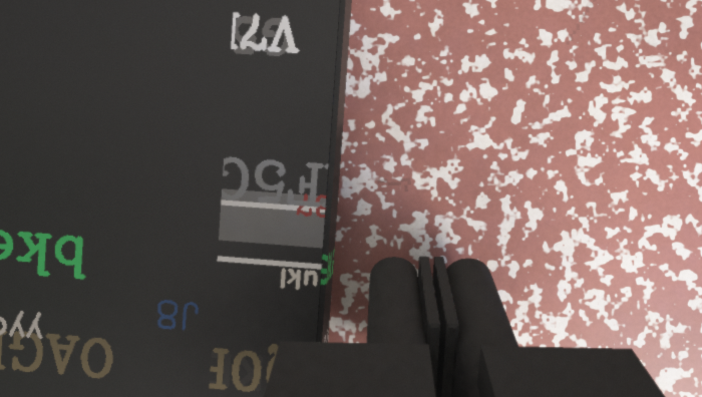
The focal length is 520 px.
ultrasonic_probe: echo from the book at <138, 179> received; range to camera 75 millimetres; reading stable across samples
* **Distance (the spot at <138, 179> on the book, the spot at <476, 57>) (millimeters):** 54
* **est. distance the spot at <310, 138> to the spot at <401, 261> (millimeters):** 22
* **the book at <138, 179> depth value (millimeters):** 75
